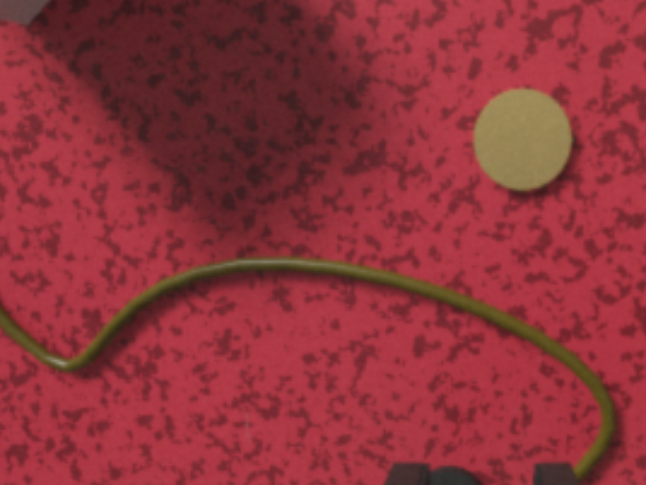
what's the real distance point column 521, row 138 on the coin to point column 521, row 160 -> 0.4cm
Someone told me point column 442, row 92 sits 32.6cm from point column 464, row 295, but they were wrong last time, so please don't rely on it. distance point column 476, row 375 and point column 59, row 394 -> 10.3cm
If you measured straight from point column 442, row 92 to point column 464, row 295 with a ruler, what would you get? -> 4.2cm
